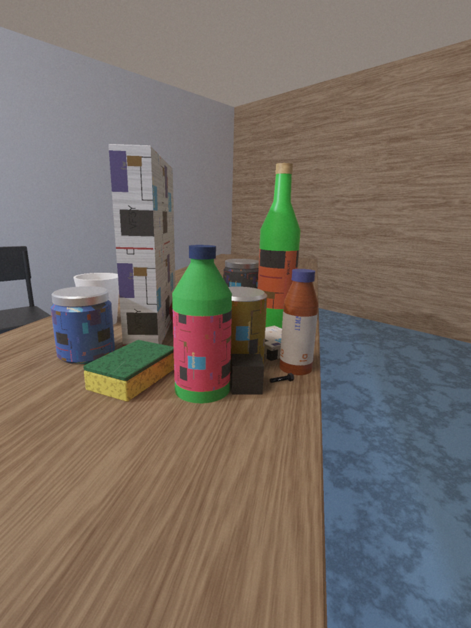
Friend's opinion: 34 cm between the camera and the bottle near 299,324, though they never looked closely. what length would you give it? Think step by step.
Distance ≈ 44.5 cm
Endpoints: (294, 374), (304, 269)
Size in the image = √((304 - 294)² + (374 - 269)²) = 105 px
Focal length ≈ 330 px
Real size = distance × size in the image / focal length = 44.5 × 105 / 330 = 14.2 cm
